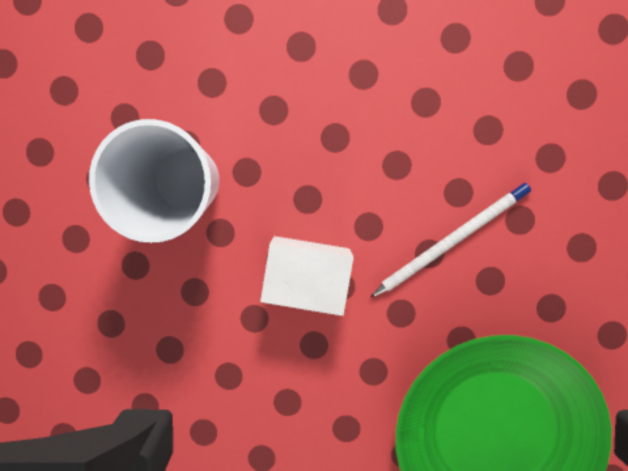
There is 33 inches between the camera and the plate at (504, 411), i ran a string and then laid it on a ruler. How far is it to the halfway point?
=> 16.5 inches
